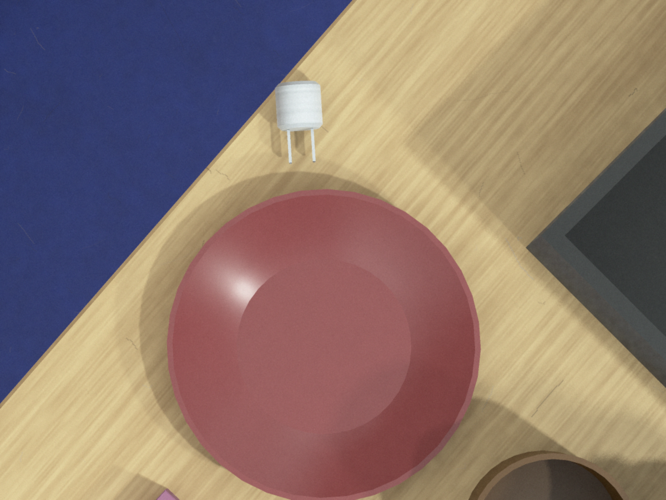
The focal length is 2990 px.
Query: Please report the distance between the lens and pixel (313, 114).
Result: Along the camera's viewing axis, pixel (313, 114) is 1.59 meters out.
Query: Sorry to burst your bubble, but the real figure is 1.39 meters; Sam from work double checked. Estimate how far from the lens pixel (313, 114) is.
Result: The z-distance from the camera to pixel (313, 114) is 1.39 meters.
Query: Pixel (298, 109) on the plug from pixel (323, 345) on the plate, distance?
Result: Taking depth into account, pixel (298, 109) on the plug and pixel (323, 345) on the plate are 0.11 meters apart.
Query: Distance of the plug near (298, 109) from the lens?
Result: Measured from the camera, the plug near (298, 109) is 1.39 meters away.
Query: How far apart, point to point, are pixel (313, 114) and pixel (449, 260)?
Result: The Euclidean distance from pixel (313, 114) to pixel (449, 260) measures 0.09 meters.
